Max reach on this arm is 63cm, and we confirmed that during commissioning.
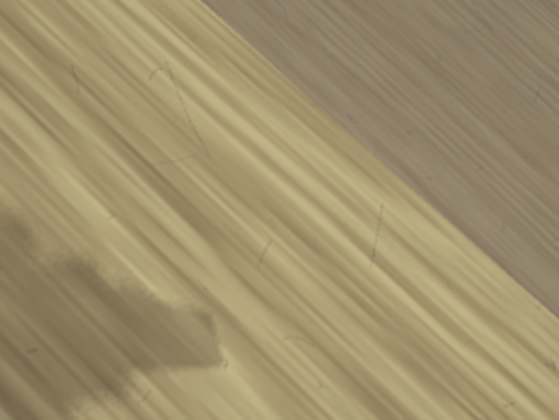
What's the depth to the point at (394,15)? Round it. The depth is 22cm.
